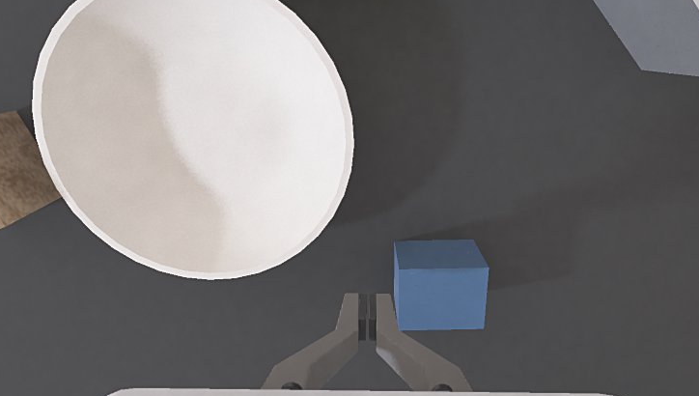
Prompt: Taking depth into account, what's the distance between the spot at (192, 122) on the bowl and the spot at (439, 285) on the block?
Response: 123 millimeters

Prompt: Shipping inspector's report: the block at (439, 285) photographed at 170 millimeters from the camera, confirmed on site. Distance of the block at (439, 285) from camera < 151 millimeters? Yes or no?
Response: no

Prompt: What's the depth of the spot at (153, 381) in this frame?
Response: 220 millimeters

